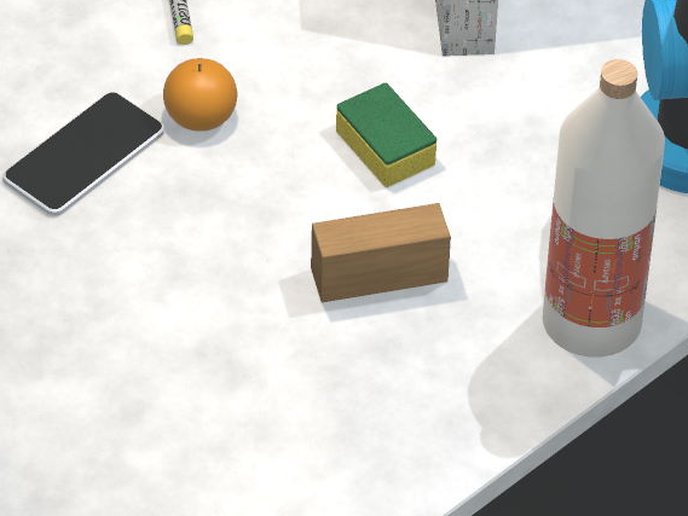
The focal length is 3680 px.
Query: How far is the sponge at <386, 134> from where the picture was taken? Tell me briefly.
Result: 3.33m or so.
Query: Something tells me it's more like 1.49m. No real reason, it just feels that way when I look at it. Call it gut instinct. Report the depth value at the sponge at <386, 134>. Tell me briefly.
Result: Close to 3.33m.
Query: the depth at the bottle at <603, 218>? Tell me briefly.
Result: Close to 3.07m.
